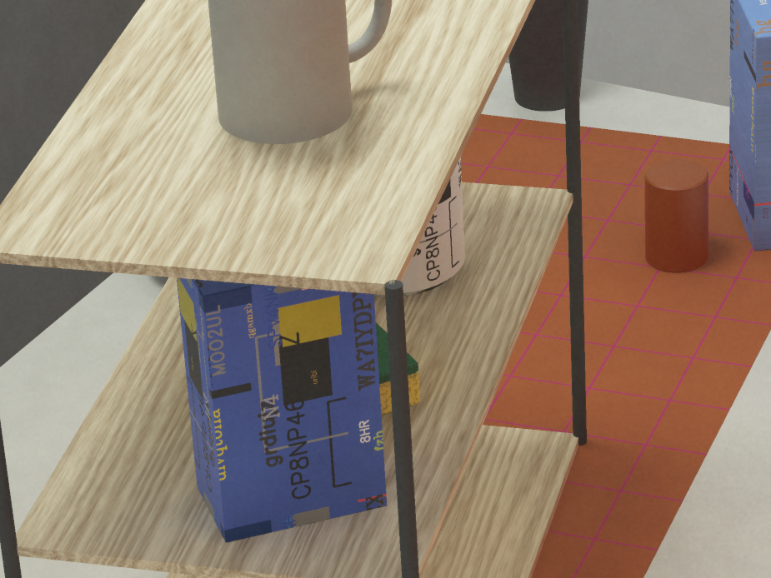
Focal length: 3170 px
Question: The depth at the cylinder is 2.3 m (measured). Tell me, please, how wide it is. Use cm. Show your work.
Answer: Depth = 230.0 cm (from the question)
Endpoints: (645, 215), (708, 215)
Span in the image = 708 - 645 = 63 px
True span = depth * span in the image / focal length = 230.0 * 63 / 3170 = 4.6 cm
